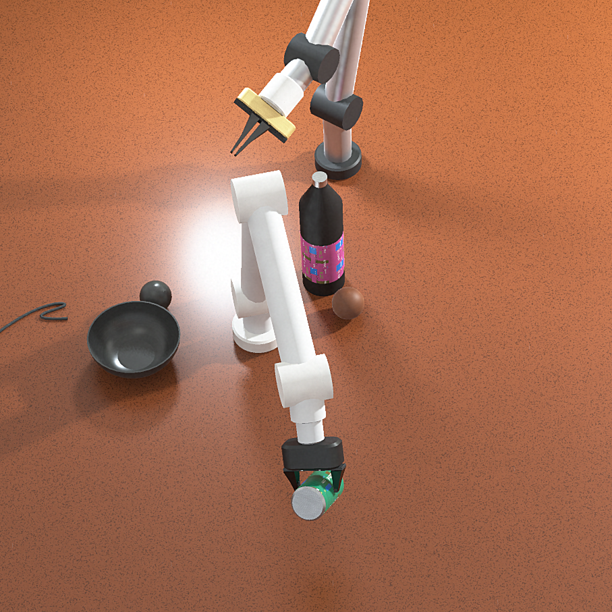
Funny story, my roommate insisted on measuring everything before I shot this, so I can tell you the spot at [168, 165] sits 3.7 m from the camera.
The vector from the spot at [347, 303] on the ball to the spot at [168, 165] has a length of 0.45 m.
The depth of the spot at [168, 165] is 3.7 m.
